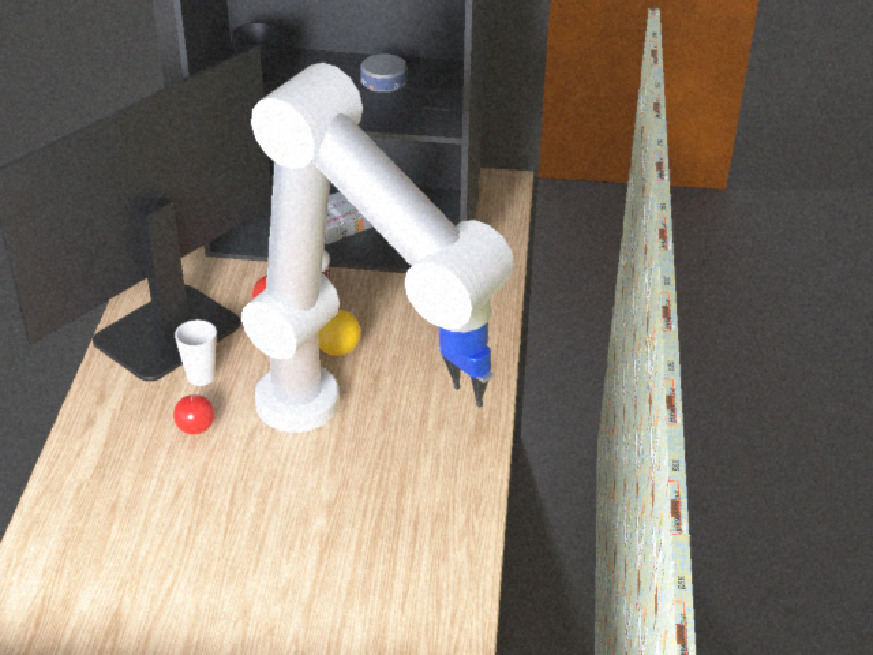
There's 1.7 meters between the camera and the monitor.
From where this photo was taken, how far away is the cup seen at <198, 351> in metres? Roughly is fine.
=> 1.7 meters
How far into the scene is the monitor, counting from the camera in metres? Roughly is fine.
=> 1.7 meters
